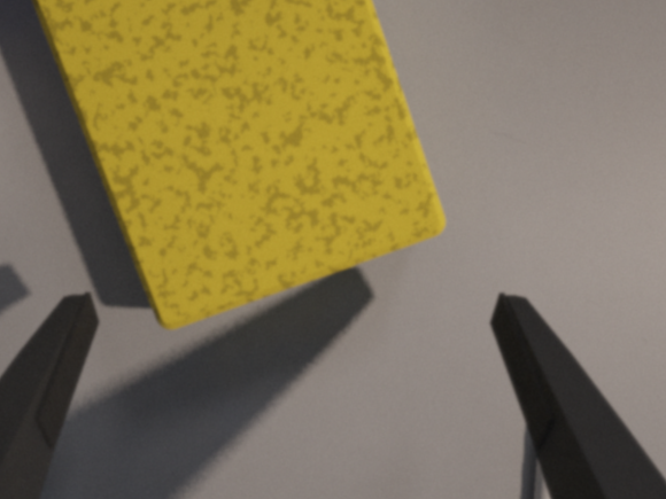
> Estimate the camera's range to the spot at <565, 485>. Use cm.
10.1 centimeters.
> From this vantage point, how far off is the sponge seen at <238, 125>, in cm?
13 centimeters.
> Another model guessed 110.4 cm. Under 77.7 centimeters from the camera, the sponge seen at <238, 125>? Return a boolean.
True
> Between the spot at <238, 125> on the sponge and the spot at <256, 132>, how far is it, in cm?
0.5 centimeters.
